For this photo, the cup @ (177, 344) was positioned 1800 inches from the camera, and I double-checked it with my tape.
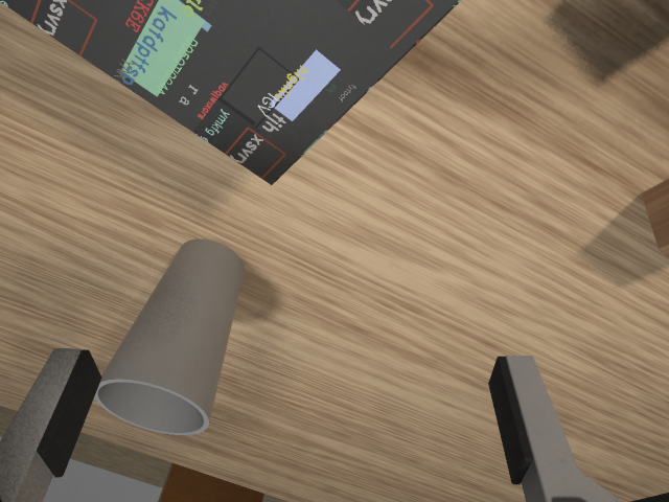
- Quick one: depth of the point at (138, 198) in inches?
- Approx. 13.5 inches
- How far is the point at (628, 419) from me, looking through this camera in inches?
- Approx. 17.6 inches
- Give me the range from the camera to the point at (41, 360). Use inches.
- Approx. 21.4 inches
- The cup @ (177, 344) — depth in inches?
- Roughly 11.8 inches. The 1800 inches figure must have the wrong number or unit.
